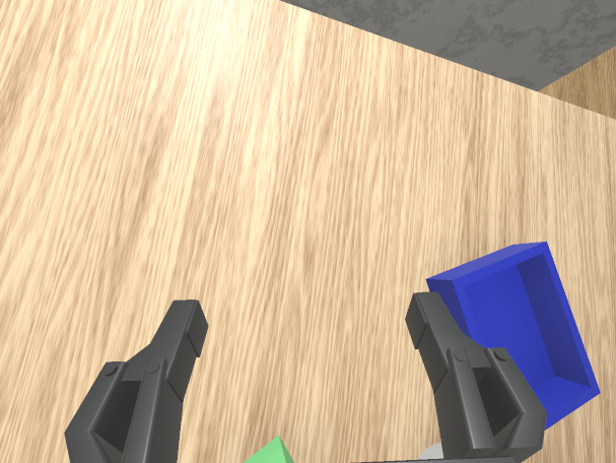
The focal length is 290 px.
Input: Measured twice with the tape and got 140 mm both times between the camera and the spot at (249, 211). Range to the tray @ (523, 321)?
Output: The depth is 168 mm.
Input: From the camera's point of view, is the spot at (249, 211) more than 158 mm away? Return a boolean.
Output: False
